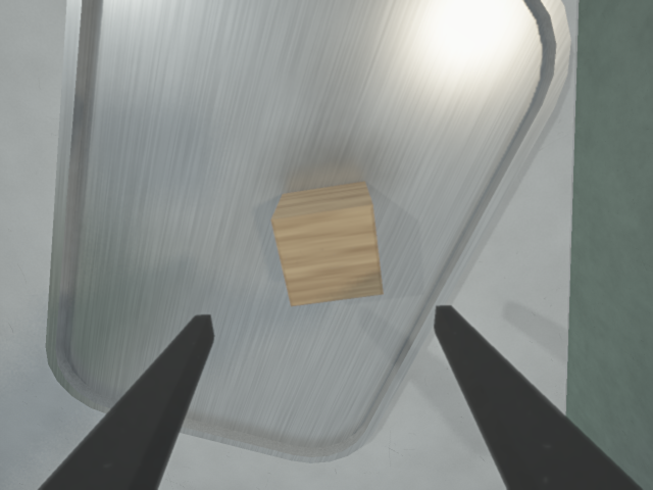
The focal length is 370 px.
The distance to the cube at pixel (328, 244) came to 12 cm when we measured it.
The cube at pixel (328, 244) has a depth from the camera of 12 cm.
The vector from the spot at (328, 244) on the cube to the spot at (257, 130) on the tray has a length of 5 cm.
